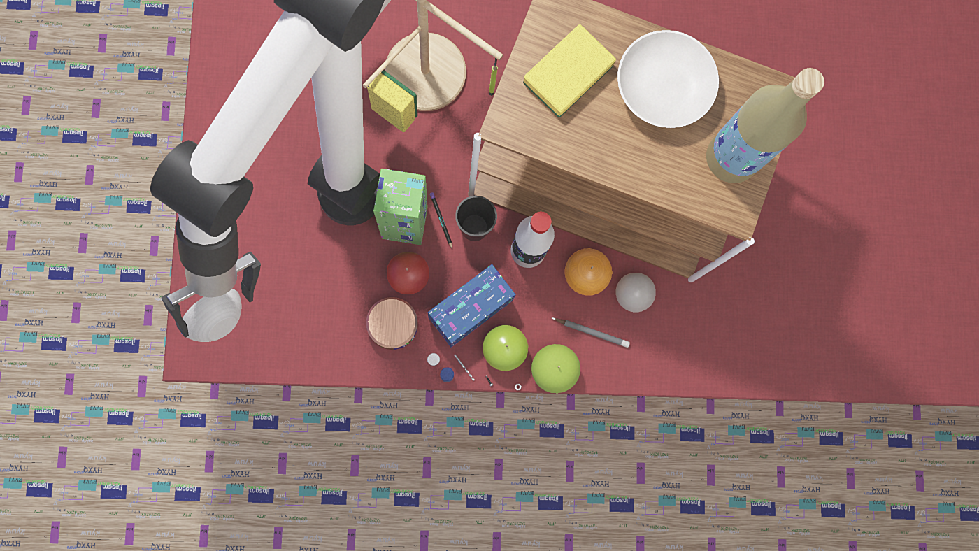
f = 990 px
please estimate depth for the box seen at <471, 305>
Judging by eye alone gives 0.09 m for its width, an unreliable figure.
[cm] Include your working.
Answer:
Actual size ≈ 6.7 cm
Endpoints: (459, 289), (484, 322)
Apparent size = √((484 − 459)² + (322 − 289)²) = 41 px
Depth = focal length × actual size / apparent size = 990 × 6.7 / 41 = 161.8 cm
